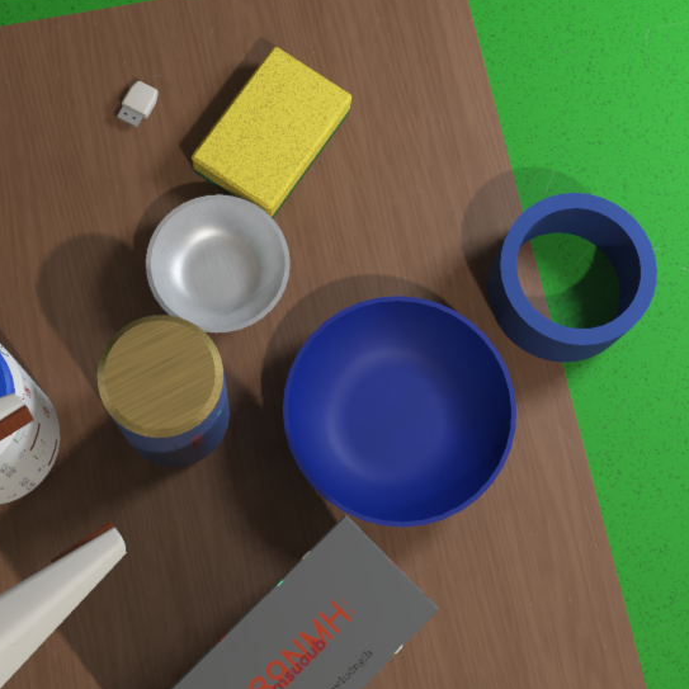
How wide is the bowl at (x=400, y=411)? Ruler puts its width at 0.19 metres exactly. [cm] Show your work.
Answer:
Actual size = 19.0 cm (as stated)
So the width is 19.0 cm.
